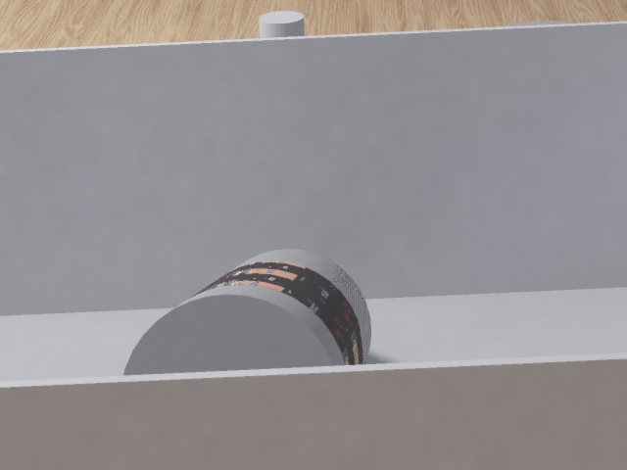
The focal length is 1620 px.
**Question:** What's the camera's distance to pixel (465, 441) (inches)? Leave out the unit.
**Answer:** 22.6

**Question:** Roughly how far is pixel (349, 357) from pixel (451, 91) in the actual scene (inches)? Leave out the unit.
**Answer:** 11.2

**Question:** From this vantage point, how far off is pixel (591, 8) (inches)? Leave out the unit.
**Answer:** 61.1

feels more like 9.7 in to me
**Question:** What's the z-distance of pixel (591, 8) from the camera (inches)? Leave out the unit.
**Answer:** 61.1

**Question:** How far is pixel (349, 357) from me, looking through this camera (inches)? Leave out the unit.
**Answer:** 27.4

